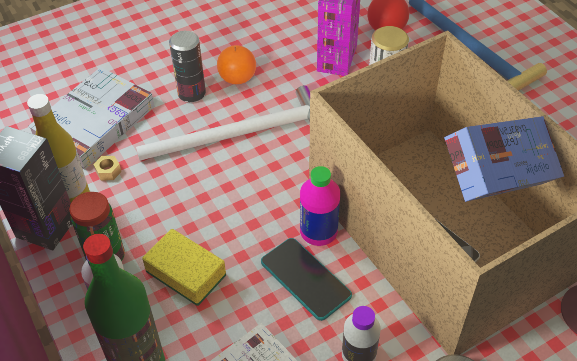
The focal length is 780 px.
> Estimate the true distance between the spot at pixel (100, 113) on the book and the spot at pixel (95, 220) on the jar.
They're about 328 mm apart.
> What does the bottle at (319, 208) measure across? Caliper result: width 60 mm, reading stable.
60 mm
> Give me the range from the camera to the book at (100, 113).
1395 mm from the camera.
